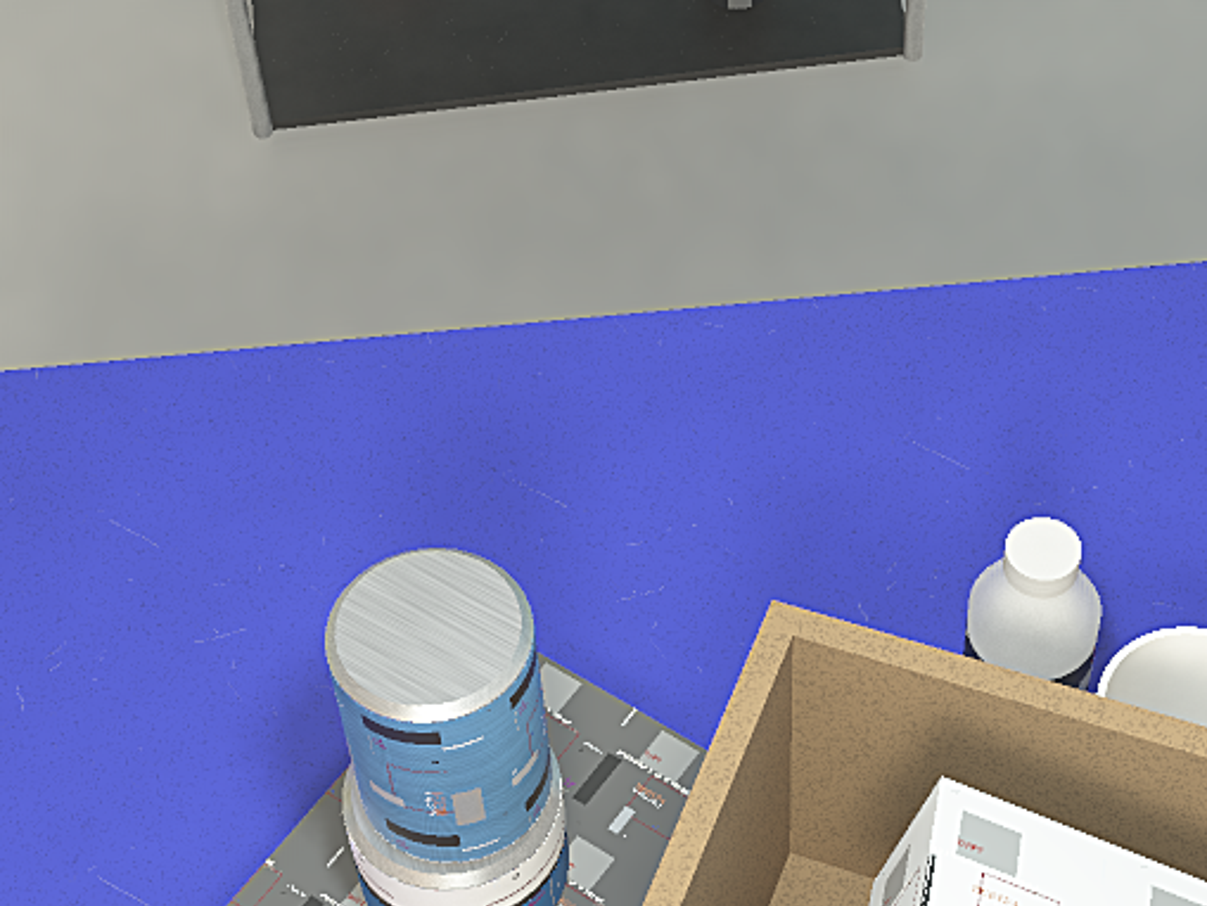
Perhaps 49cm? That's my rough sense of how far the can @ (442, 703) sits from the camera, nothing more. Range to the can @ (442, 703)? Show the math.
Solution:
Real size ~ 7.2 cm
Edge pixels: (344, 729), (539, 681)
Size in pixels = sqrt((539 - 344)**2 + (729 - 681)**2) = 201 px
Focal length ~ 2750 px
Depth = focal length * real size / size in pixels = 2750 * 7.2 / 201 = 98.5 cm
